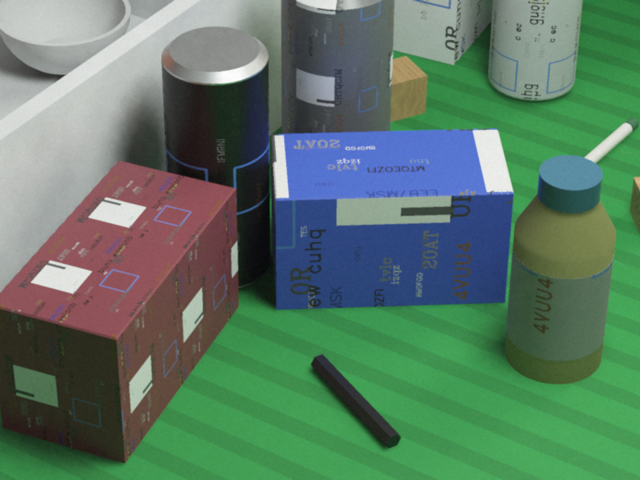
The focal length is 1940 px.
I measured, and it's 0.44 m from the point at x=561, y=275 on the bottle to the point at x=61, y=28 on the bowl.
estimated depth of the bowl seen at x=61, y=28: 1.235 m
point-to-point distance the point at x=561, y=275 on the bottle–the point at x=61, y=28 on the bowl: 0.44 m
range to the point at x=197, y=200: 0.965 m
